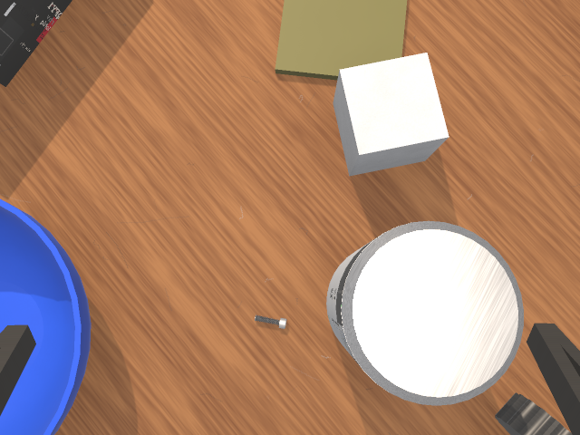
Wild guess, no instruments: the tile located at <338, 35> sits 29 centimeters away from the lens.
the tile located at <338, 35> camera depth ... 32.3 centimeters
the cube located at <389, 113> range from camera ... 26.9 centimeters
